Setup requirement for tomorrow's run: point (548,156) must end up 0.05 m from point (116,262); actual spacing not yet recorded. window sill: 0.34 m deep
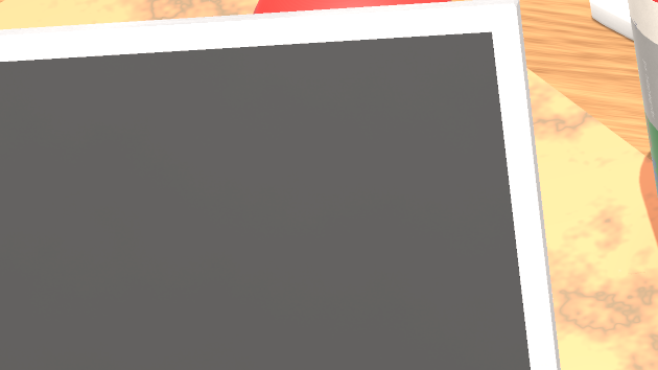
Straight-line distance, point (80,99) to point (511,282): 0.16 m.
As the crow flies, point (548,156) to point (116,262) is 0.29 m.
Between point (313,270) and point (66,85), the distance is 0.1 m.
